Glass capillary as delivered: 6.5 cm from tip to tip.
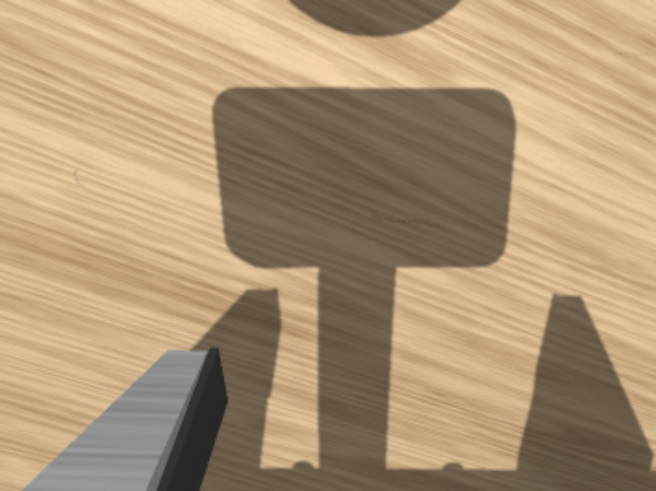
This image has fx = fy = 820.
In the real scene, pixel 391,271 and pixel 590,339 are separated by 5.5 cm, point to point.
